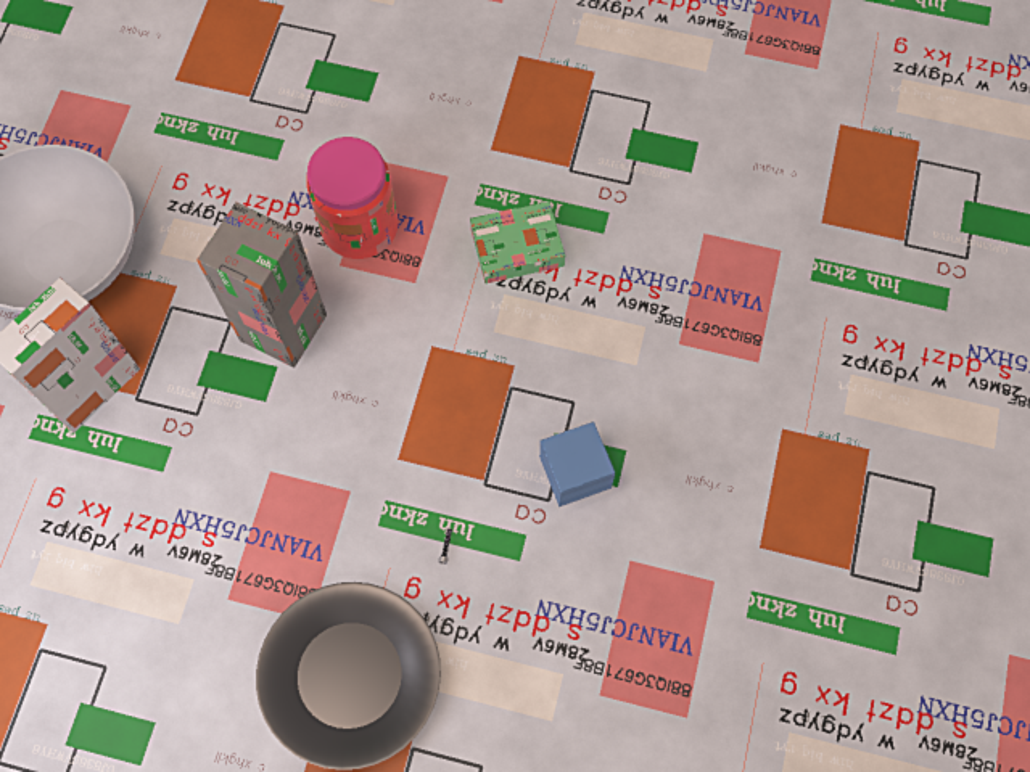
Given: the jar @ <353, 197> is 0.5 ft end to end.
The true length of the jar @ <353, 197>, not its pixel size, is 0.5 ft.
